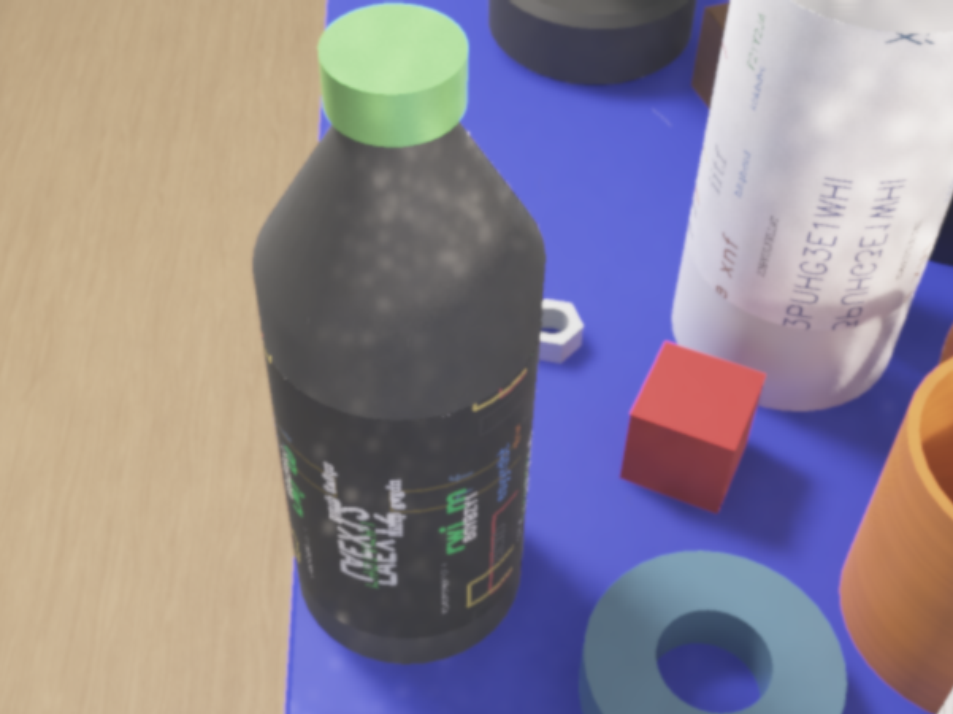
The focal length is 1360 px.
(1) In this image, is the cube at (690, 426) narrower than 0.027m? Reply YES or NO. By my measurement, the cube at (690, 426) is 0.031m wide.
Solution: NO.
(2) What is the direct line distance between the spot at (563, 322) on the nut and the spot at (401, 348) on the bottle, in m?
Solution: 0.169m.
